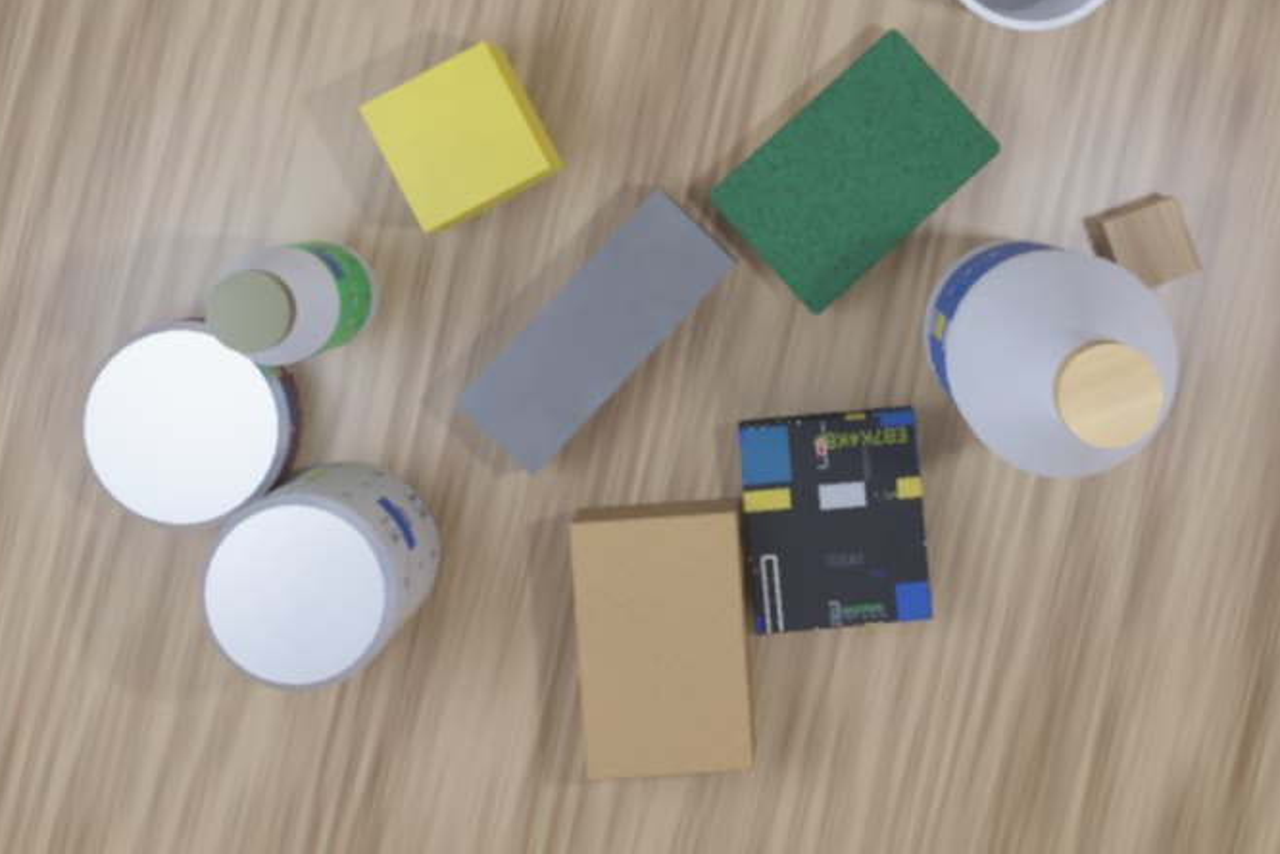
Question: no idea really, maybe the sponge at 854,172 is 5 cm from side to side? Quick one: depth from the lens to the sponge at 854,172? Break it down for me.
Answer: Real span ≈ 6.6 cm
Edges: (799, 110), (909, 232)
Span in the image = √((909 - 799)² + (232 - 110)²) = 164 px
Focal length ≈ 2340 px
Depth = focal length × real span / span in the image = 2340 × 6.6 / 164 = 94.2 cm
